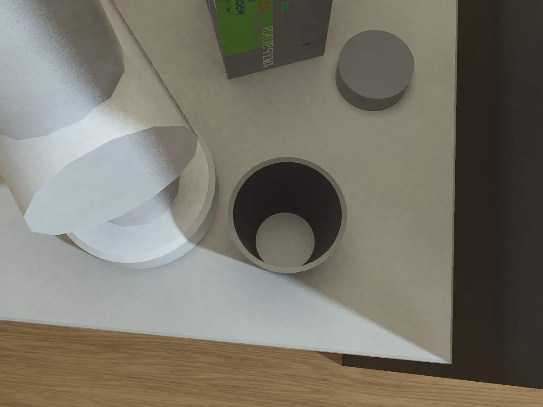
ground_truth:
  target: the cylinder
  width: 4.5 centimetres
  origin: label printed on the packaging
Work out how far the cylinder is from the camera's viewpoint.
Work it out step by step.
Actual size ≈ 4.5 cm, as given
Opposite edges: (337, 62), (411, 78)
Size in the image = sqrt((411 - 337)^2 + (78 - 62)^2) = 76 px
Focal length ≈ 590 px
Depth = focal length * actual size / size in the image = 590 * 4.5 / 76 = 34.9 cm
